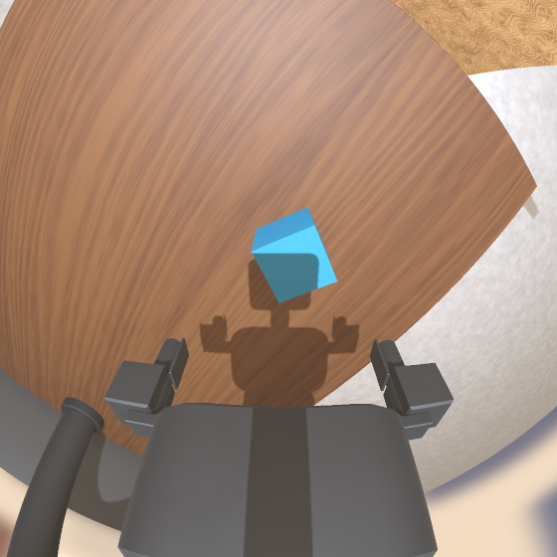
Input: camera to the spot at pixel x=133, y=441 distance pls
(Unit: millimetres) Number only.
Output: 442
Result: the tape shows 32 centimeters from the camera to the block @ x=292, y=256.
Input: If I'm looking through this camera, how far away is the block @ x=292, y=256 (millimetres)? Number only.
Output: 320
